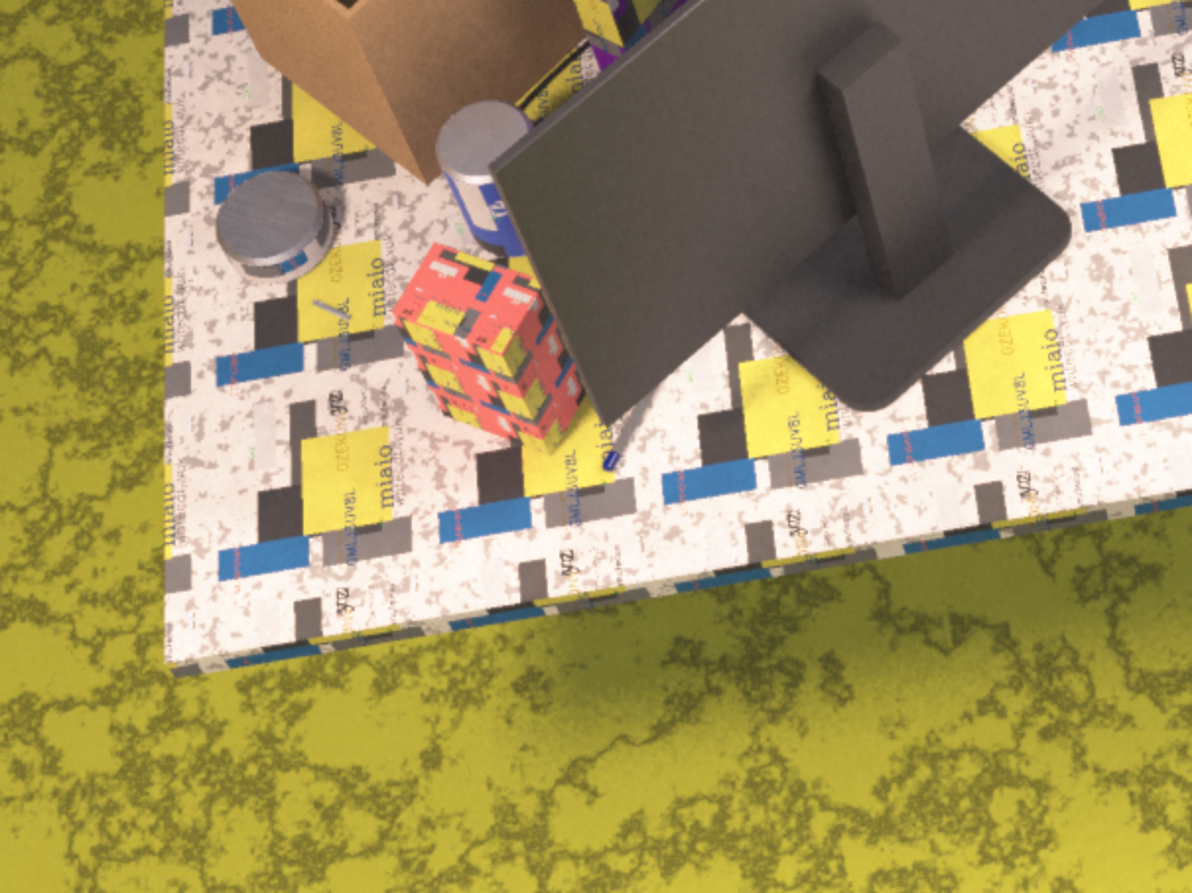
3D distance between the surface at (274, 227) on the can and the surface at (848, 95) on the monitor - 0.54 m
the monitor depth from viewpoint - 2.16 m
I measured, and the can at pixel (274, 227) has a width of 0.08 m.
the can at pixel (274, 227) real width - 0.08 m
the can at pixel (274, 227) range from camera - 2.39 m
